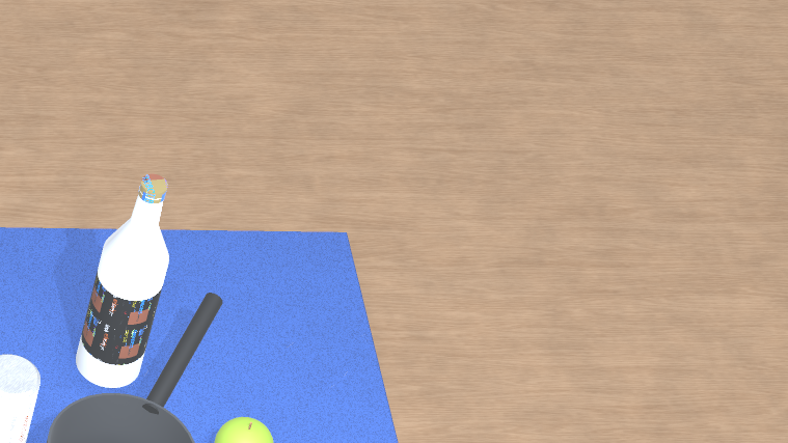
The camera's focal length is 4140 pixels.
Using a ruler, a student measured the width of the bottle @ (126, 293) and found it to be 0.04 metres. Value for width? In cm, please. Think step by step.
Actual span = 4.0 cm (given)
So the width is 4.0 cm.
